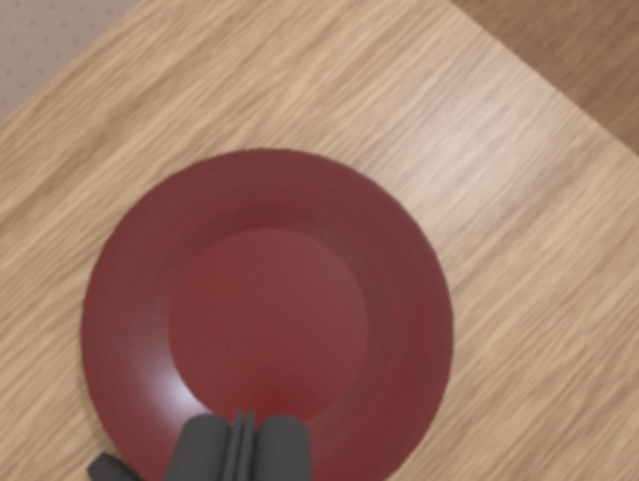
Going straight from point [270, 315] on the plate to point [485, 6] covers 57 in.
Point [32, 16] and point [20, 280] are 20 in apart.
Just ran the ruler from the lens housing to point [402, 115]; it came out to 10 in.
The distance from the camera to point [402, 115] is 10 in.
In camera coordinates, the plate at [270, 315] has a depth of 9 in.
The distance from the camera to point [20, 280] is 9 in.
